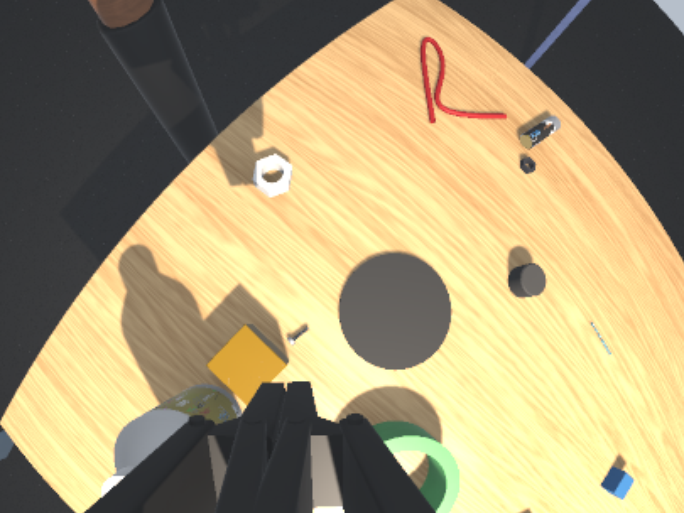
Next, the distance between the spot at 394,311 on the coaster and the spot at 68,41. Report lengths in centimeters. 220.5
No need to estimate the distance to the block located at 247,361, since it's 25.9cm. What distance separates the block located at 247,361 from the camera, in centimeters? 25.9
